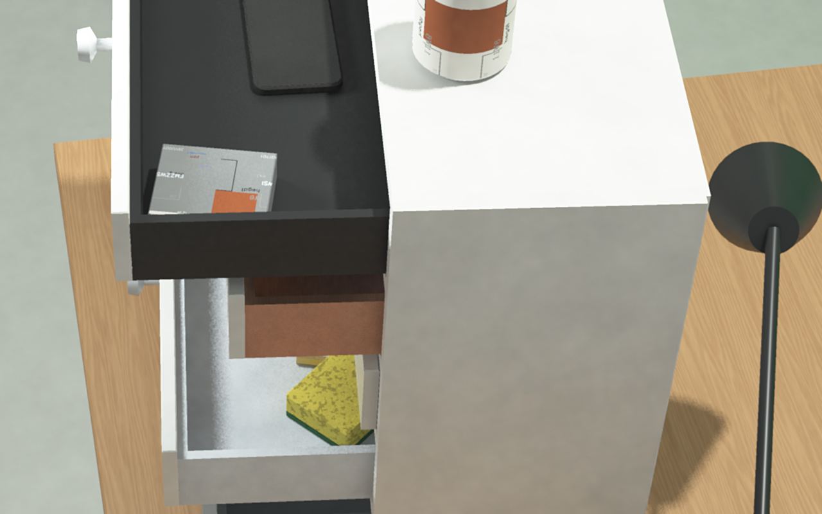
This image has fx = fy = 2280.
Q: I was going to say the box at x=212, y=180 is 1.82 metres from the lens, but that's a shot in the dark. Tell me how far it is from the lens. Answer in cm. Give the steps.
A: Actual span ≈ 8.8 cm
Opposite edges: (155, 179), (274, 189)
Span in the image = sqrt((274 - 155)^2 + (189 - 179)^2) = 119 px
Depth = focal length * actual span / span in the image = 2280 * 8.8 / 119 = 168.6 cm
